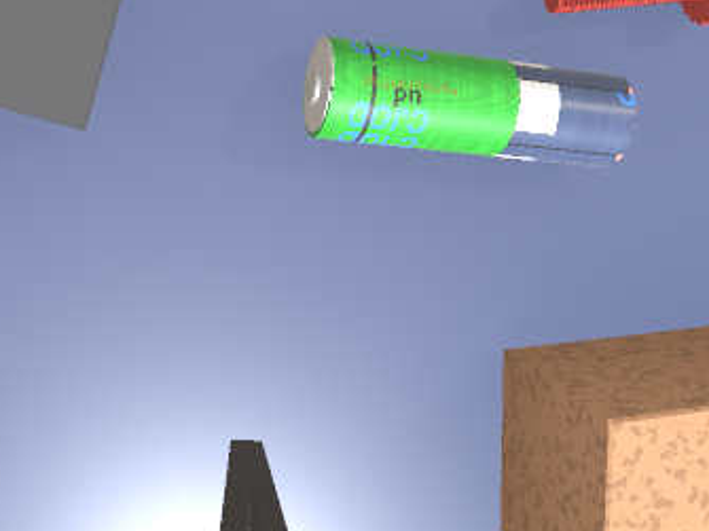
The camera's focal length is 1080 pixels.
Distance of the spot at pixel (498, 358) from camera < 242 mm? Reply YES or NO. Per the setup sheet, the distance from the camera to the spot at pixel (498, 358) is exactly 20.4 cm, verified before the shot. YES
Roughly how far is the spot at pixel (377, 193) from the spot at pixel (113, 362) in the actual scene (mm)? approximately 54 mm
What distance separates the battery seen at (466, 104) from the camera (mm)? approximately 173 mm
